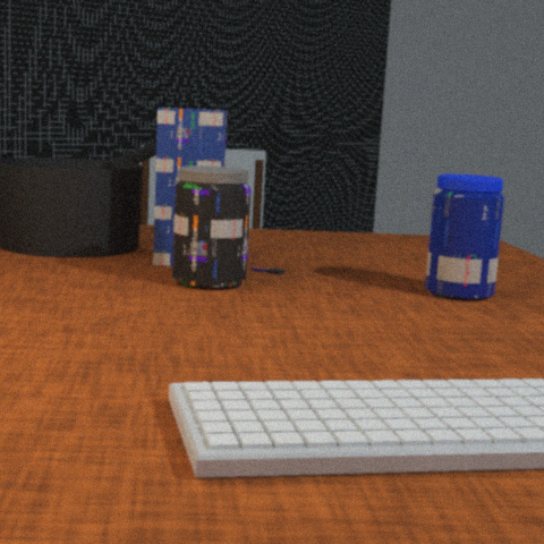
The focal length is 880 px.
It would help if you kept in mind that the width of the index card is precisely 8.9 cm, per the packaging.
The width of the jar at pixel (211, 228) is 8.4 cm.
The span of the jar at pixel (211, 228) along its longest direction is 13.5 cm.
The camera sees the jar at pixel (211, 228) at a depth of 96 cm.
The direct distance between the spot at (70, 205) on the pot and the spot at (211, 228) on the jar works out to 24.7 cm.
